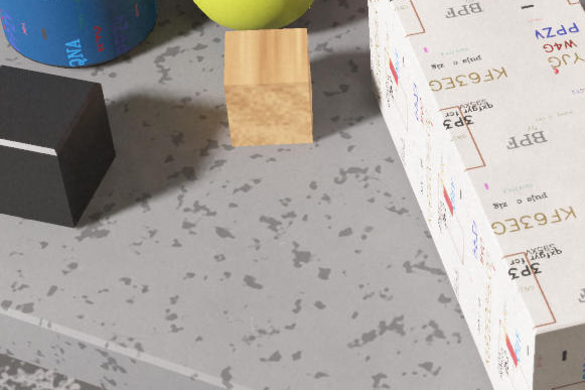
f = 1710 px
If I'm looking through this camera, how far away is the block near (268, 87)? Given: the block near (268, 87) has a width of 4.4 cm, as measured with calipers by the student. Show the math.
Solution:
Real size = 4.4 cm (as stated)
Opposite edges: (225, 89), (310, 85)
Size in pixels = √((310 − 225)² + (89 − 85)²) = 85 px
Depth = focal length × real size / size in pixels = 1710 × 4.4 / 85 = 88.5 cm
